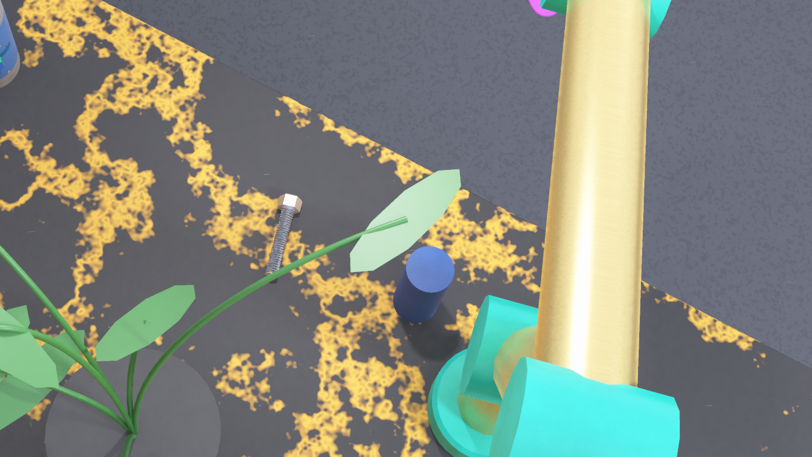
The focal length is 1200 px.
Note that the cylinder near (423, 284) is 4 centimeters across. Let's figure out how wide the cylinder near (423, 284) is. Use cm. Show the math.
Physical span = 4.0 cm, as given
So the width is 4.0 cm.
